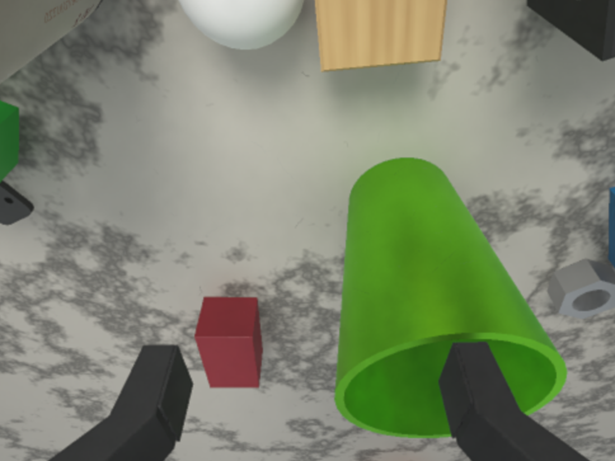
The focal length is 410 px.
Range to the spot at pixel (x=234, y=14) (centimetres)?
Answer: approximately 11.2 centimeters
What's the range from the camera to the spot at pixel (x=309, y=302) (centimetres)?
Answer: approximately 26.2 centimeters
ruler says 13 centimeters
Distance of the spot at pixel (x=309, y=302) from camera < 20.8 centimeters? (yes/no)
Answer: yes
